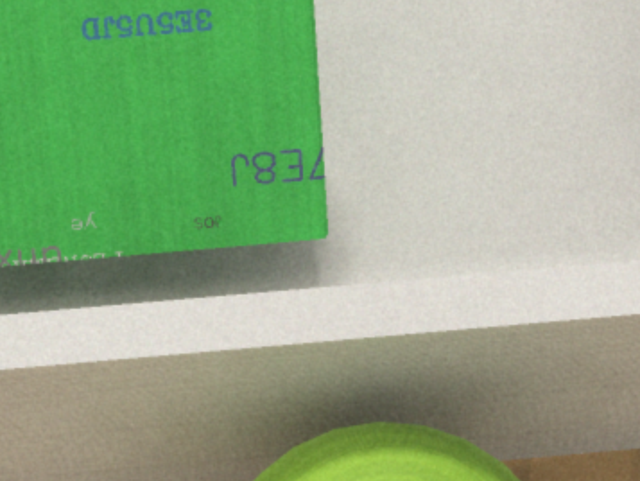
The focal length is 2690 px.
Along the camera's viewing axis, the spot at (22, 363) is 51.7 cm out.
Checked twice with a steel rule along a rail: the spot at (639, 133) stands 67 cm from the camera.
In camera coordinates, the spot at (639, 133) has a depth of 67 cm.
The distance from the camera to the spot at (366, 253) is 65.5 cm.
